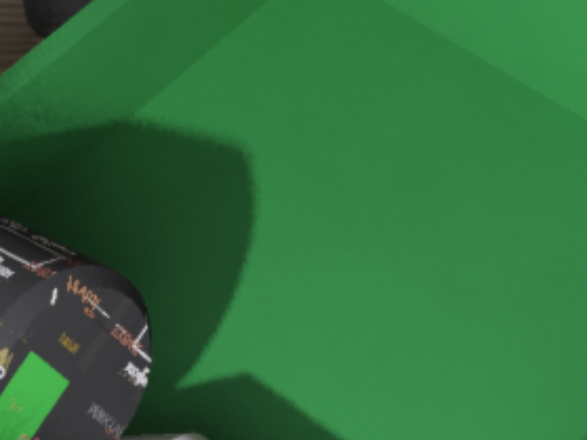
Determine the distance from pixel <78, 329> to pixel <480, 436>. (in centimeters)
~19.1 cm
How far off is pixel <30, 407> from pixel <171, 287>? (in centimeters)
~16.8 cm
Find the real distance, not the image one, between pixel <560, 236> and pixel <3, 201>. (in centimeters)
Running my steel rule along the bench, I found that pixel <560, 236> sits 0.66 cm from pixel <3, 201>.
Roughly 24.1 cm. The 0.66 cm figure must have the wrong number or unit.
